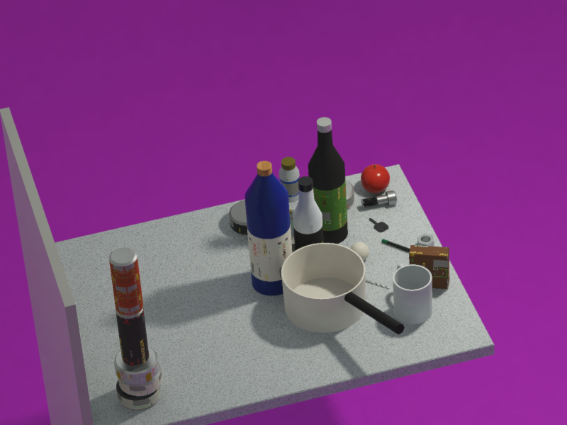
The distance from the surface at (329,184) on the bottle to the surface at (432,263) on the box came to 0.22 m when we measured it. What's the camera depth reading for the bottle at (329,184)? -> ~4.04 m
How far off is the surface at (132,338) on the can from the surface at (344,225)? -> ~0.52 m
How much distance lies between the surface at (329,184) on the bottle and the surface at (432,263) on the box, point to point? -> 0.22 m
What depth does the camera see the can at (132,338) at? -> ~3.76 m
